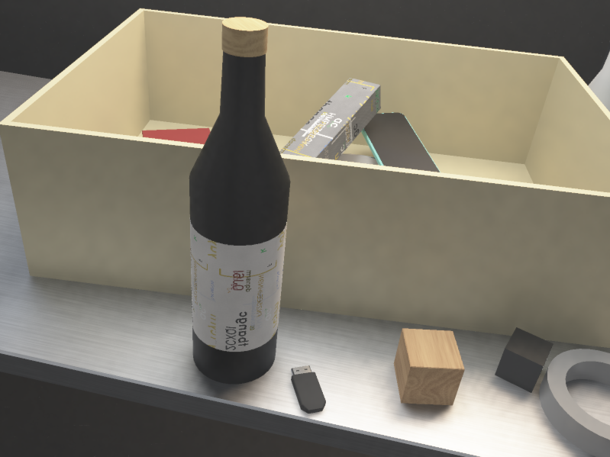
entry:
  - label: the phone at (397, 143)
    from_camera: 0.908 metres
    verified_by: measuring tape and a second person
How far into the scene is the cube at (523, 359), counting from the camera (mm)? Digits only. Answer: 599
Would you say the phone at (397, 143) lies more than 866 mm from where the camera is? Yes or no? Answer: Yes
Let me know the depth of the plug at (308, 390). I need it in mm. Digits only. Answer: 578
